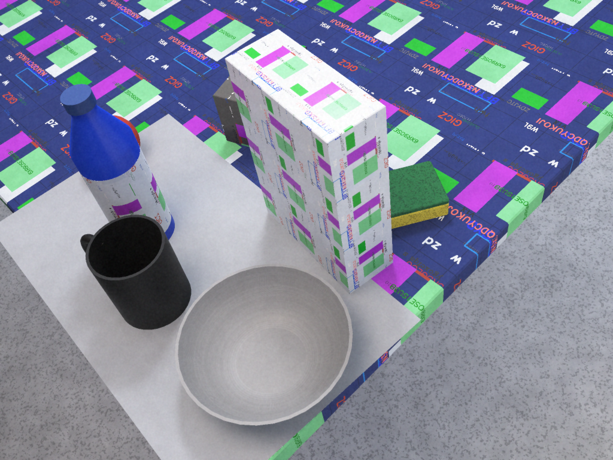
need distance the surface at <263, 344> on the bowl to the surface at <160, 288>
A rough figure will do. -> From the surface at <263, 344> on the bowl to the surface at <160, 288> it is 12 cm.
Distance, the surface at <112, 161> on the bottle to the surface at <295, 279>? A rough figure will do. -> The direct distance between the surface at <112, 161> on the bottle and the surface at <295, 279> works out to 22 cm.
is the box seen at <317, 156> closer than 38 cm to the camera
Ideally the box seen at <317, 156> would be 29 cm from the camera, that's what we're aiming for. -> nope
